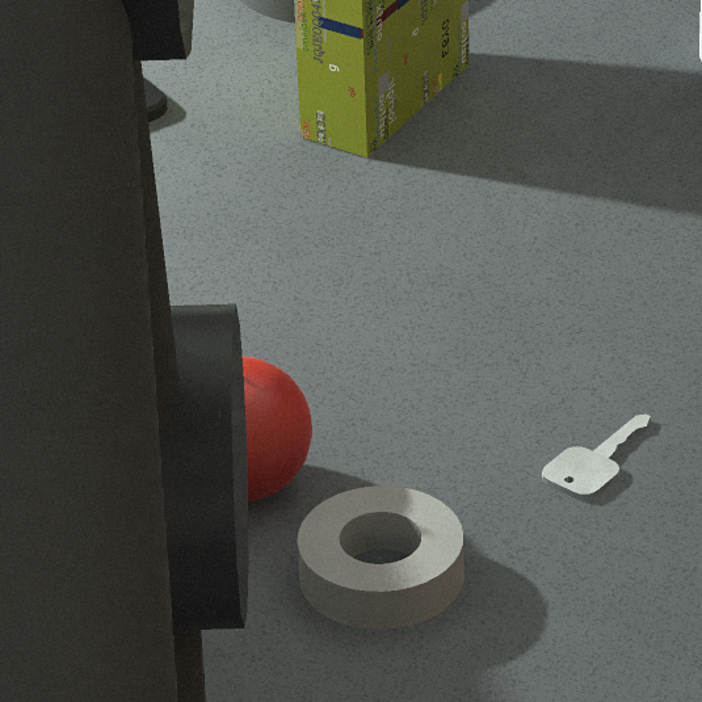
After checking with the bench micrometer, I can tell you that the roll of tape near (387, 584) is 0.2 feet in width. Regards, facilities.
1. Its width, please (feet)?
0.2 feet
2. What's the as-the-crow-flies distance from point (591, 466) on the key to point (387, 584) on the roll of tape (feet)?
0.4 feet
